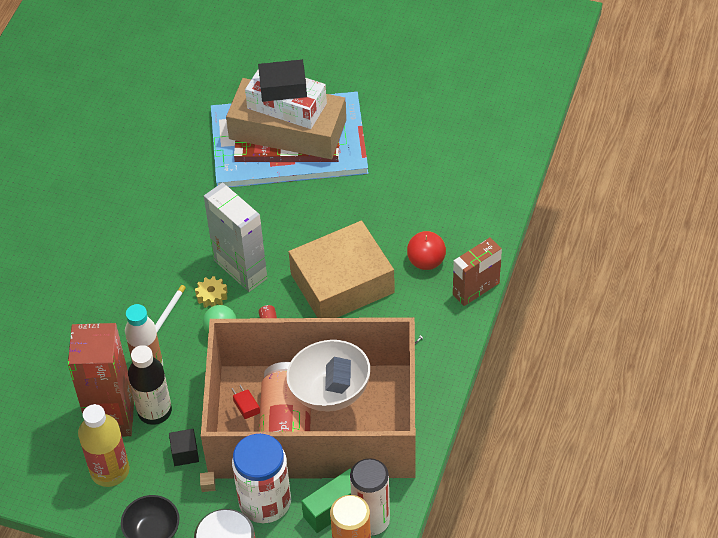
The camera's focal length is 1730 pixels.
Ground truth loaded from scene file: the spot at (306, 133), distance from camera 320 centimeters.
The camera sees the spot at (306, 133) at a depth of 320 centimeters.
